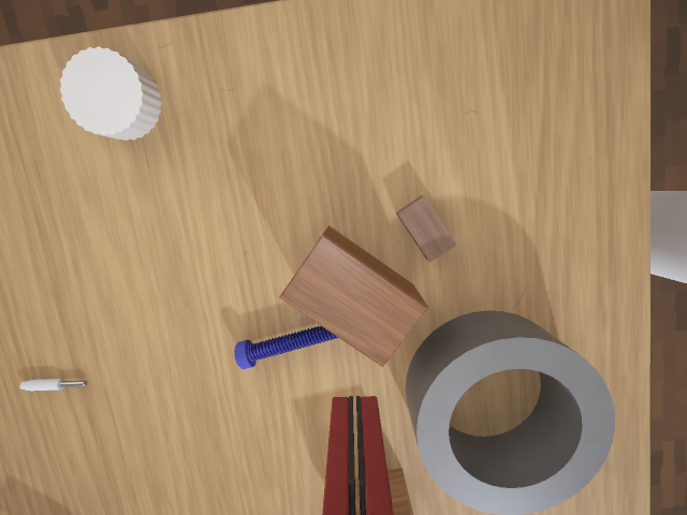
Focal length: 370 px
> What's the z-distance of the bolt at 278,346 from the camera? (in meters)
0.247
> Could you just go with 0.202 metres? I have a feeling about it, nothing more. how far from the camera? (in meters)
0.247
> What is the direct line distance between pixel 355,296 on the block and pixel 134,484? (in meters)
0.239
